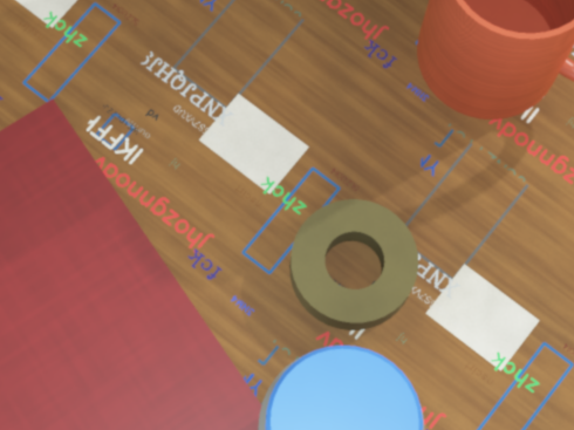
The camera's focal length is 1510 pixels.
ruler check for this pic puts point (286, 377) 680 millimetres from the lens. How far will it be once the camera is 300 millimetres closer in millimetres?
That would be 380 millimetres.

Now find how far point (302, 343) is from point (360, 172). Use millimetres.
Straight line: 103 millimetres.

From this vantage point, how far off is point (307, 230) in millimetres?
816 millimetres.

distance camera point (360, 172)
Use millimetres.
It's 846 millimetres away.

